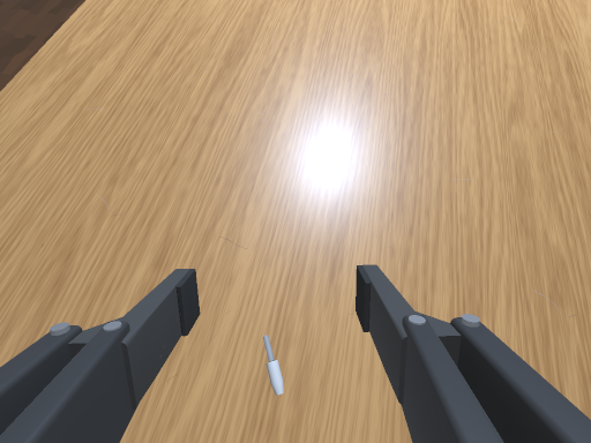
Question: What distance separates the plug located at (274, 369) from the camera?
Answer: Around 21.4 centimetres.

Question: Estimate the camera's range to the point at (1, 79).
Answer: Somewhere near 149.6 centimetres.

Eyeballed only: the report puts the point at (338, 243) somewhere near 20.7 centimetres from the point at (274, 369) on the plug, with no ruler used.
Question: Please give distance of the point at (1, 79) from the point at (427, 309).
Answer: About 207.6 centimetres apart.

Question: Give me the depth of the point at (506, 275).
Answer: I'd estimate 25.5 centimetres.

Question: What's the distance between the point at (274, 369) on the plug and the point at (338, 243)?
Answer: Somewhere around 10.8 centimetres.

